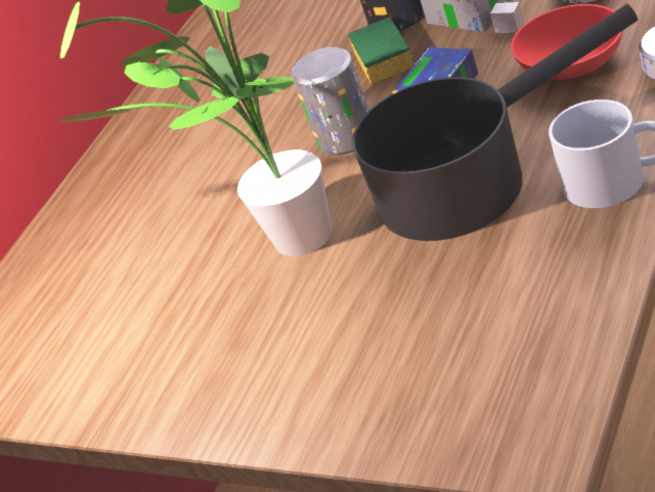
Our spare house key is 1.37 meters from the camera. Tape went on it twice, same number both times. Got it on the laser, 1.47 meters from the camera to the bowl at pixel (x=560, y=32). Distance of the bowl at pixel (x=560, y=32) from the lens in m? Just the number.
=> 1.47
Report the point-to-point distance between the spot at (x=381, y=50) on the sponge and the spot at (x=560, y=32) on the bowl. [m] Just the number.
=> 0.2
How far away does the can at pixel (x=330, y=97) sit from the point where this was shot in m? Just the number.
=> 1.4
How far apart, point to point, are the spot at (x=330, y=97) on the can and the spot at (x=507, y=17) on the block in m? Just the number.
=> 0.25
